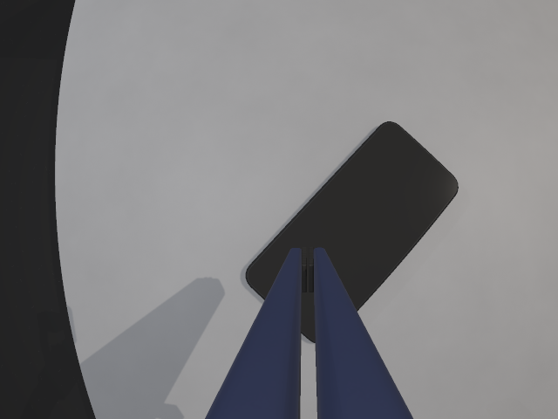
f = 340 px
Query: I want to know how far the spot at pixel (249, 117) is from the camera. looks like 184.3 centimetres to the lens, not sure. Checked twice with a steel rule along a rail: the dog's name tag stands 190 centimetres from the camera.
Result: 24.5 centimetres.
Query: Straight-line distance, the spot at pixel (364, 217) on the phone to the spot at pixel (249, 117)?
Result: 11 centimetres.
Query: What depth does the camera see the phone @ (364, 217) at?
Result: 22.1 centimetres.
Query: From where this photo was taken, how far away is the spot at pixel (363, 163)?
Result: 22.5 centimetres.
